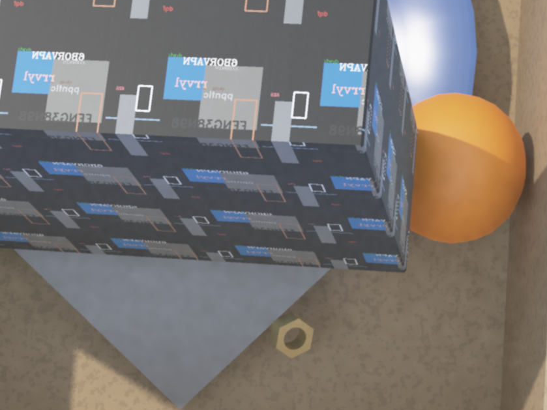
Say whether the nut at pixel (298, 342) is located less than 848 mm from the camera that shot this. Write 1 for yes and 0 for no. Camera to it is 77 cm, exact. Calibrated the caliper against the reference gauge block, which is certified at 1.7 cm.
1.

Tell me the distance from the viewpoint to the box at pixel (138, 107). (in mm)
Around 569 mm.

